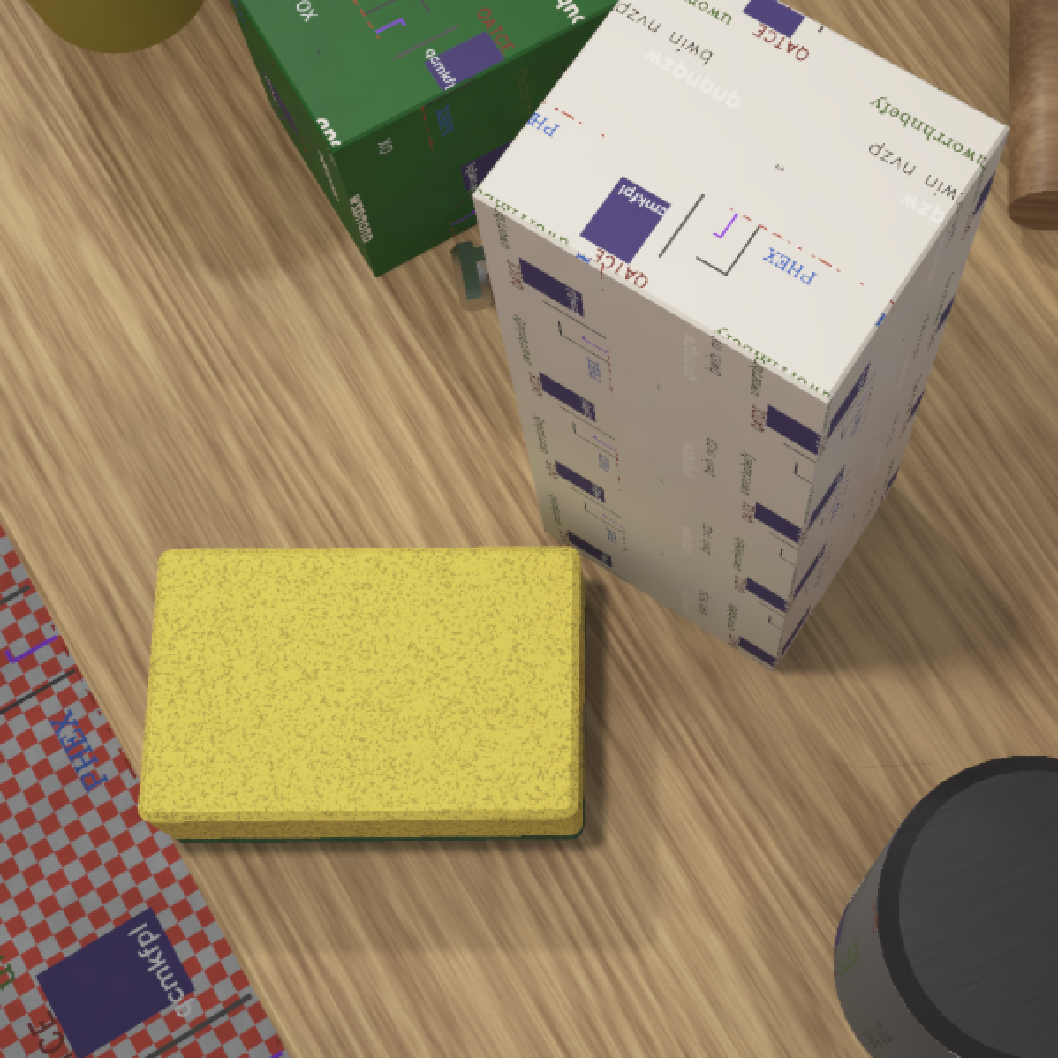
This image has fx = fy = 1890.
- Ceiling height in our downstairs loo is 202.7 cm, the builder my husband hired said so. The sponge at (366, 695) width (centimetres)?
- Maybe 7.6 cm.
